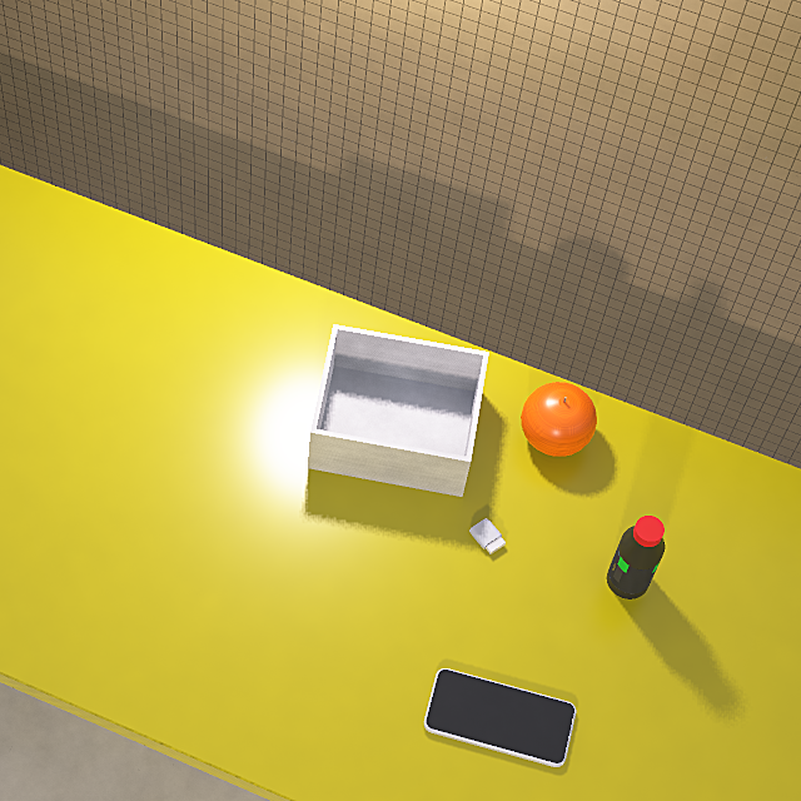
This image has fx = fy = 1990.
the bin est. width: 0.18 m
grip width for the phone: 0.07 m
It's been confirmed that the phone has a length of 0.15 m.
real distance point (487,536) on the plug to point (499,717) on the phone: 0.21 m
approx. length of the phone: 0.15 m
